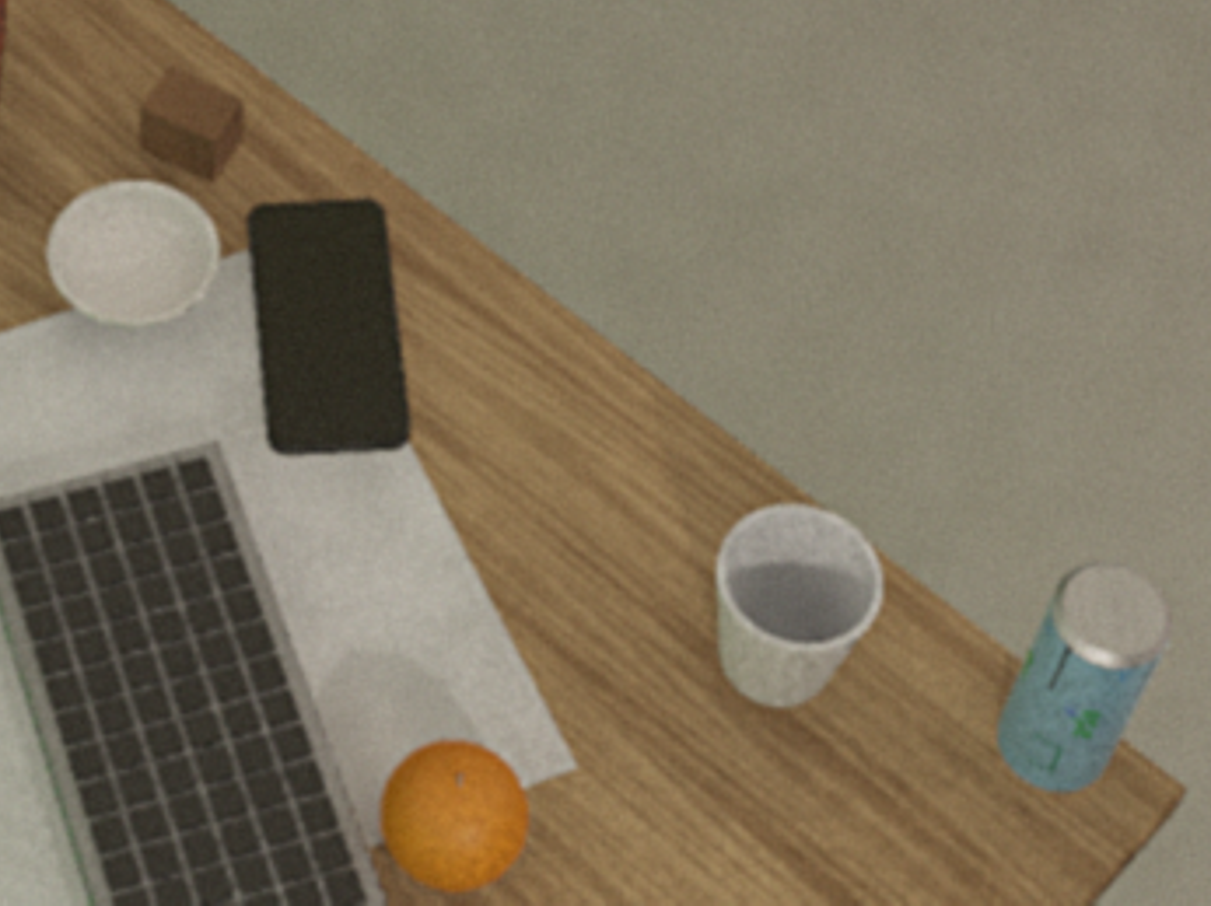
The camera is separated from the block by 1.82 m.
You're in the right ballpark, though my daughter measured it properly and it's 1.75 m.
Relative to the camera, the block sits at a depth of 1.75 m.
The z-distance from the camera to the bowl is 1.74 m.
